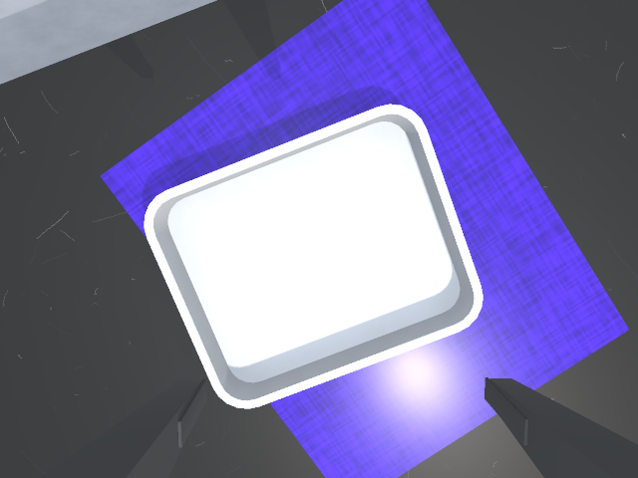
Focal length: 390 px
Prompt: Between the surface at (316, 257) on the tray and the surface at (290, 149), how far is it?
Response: 10.3 centimeters

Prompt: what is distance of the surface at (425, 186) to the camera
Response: 36.3 centimeters

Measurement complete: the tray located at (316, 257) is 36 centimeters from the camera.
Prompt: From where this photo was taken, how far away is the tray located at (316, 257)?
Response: 36 centimeters

